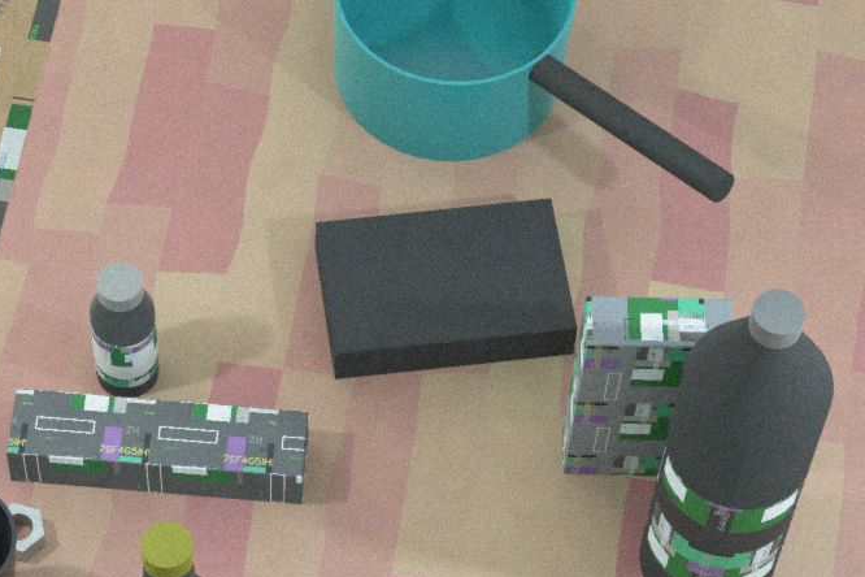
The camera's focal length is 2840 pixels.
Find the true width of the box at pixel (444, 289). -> 0.11 meters wide.
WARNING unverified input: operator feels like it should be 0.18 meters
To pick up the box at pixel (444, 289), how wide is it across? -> Around 0.11 meters, I'd say.
